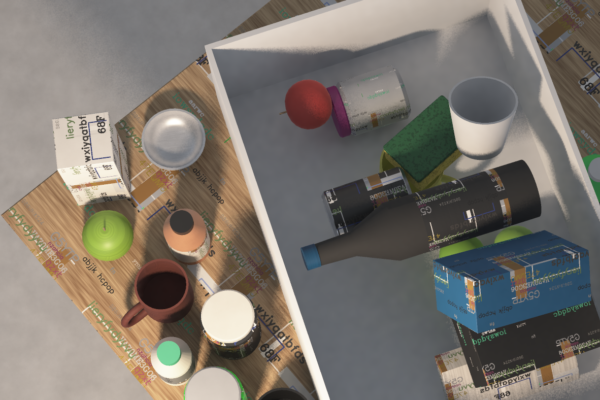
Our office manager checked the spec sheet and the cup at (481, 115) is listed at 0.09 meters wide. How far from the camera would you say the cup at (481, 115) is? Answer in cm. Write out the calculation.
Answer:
Actual size ≈ 9.0 cm (given)
Edges: (449, 106), (510, 127)
Apparent size = √((510 - 449)² + (127 - 106)²) = 65 px
Focal length ≈ 1830 px
Distance from the camera = focal length × actual size / apparent size = 1830 × 9.0 / 65 = 253.4 cm
